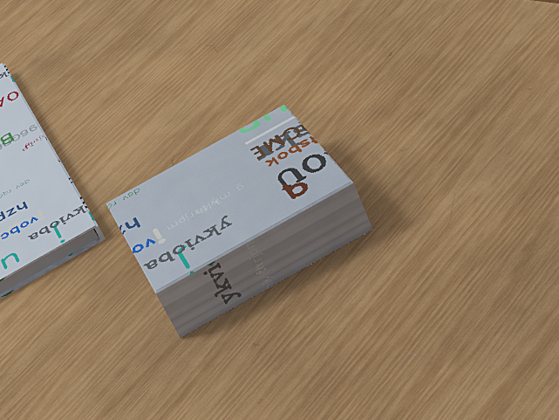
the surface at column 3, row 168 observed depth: 26 inches
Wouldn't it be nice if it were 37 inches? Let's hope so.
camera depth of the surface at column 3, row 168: 26 inches
